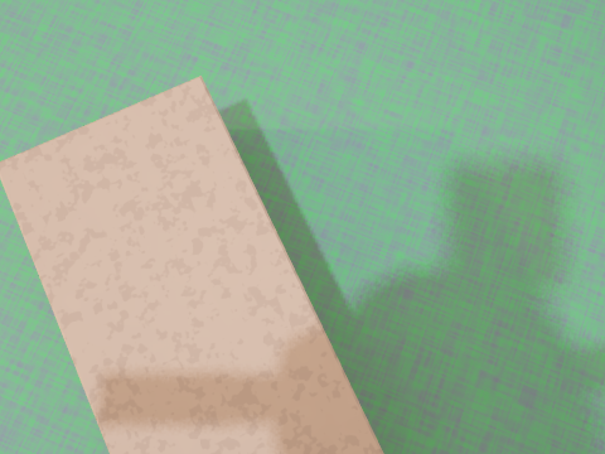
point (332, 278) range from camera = 25.9 cm
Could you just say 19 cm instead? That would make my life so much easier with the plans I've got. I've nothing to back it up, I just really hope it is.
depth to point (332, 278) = 25.9 cm
